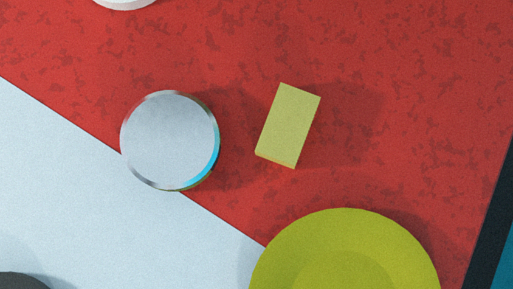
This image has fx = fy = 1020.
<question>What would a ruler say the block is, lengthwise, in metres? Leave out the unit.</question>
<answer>0.065</answer>
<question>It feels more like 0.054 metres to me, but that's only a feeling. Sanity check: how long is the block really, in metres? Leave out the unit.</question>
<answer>0.065</answer>
